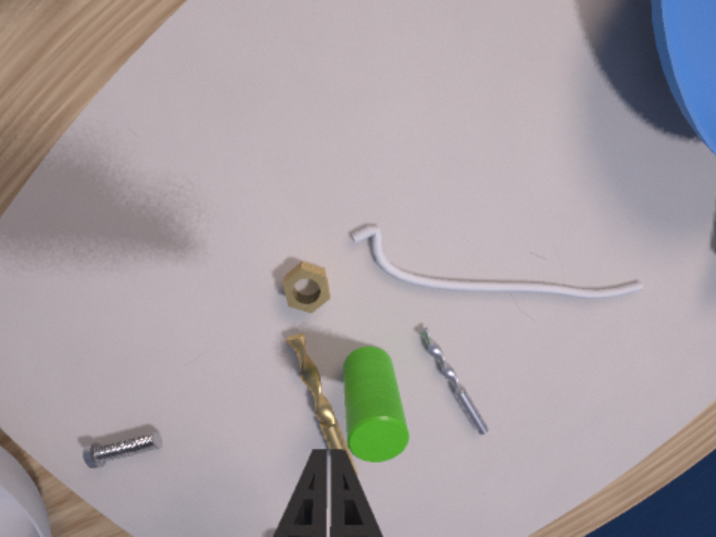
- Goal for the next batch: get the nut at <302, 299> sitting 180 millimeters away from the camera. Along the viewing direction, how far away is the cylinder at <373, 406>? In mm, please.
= 191
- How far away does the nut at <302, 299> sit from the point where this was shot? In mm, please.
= 221
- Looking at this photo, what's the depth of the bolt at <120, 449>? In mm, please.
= 241
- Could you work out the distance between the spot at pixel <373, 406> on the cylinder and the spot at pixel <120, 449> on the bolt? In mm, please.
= 157
